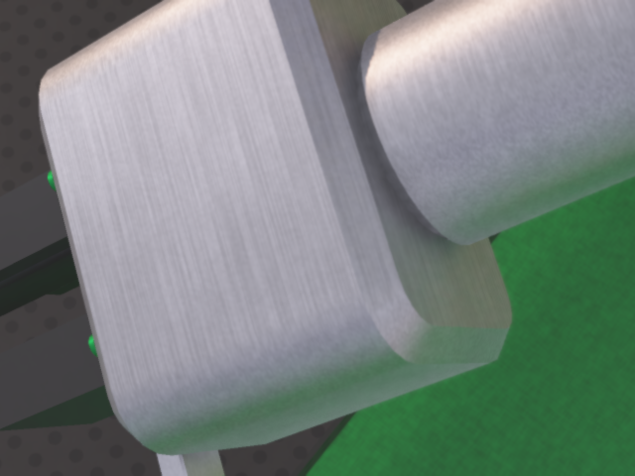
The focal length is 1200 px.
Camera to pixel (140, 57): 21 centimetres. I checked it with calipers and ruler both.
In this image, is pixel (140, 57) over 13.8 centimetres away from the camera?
Yes.
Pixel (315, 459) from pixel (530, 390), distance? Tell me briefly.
Straight line: 90.7 centimetres.
